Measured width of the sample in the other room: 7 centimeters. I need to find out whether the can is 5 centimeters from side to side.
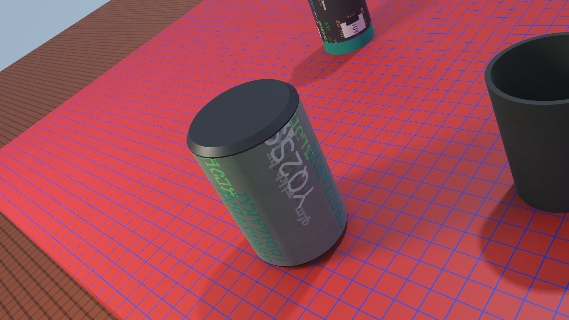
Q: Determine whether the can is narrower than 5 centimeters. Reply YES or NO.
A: NO
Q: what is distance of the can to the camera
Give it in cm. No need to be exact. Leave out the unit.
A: 26
